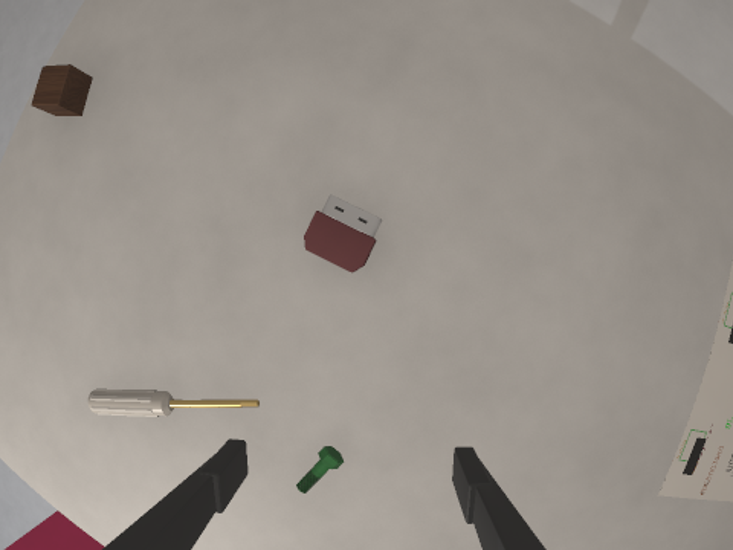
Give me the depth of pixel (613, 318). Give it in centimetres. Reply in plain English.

23.4 cm or so.

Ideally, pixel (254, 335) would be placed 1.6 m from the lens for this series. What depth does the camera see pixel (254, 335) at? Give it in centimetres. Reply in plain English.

It's 24.8 cm away.

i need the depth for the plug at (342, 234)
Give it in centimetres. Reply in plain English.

23.2 cm from the camera.

